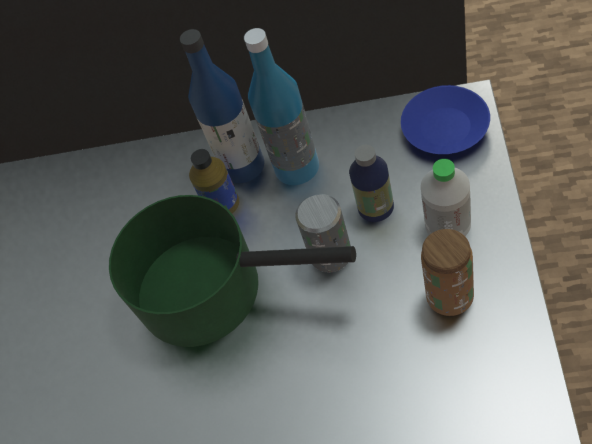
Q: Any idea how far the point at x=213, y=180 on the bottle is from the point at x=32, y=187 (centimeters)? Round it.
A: 39
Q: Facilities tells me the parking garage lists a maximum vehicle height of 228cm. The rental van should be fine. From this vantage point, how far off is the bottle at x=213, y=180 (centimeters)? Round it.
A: 128
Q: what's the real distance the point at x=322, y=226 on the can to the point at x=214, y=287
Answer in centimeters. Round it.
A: 22
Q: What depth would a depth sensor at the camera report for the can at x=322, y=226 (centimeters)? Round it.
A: 116
